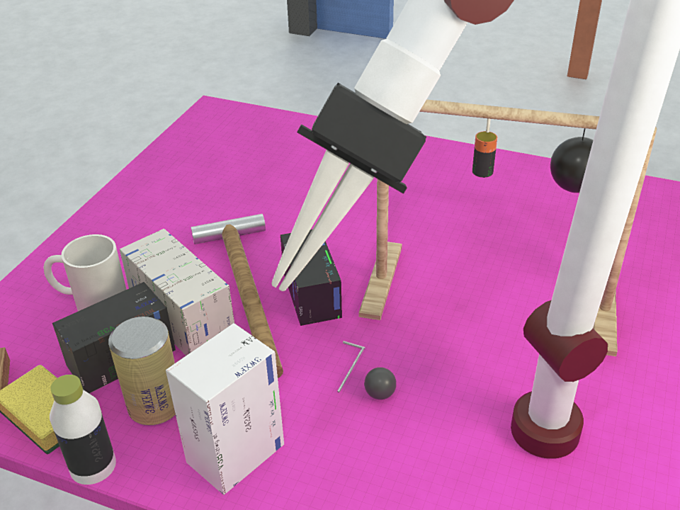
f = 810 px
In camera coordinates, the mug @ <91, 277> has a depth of 1.057 meters.
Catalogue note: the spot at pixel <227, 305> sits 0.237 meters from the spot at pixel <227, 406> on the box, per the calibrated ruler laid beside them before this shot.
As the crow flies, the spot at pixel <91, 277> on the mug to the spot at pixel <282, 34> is 3.072 meters.
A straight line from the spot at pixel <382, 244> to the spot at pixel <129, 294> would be 0.343 meters long.
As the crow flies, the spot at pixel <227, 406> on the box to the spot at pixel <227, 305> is 0.237 meters.
